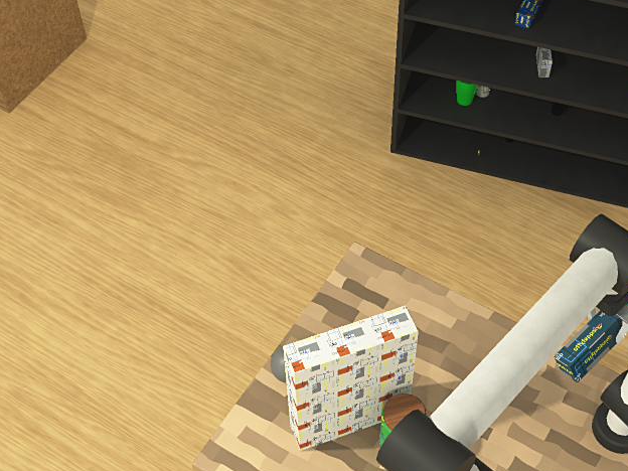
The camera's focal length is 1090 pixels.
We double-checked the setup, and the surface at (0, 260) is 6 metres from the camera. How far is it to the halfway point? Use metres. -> 3 metres
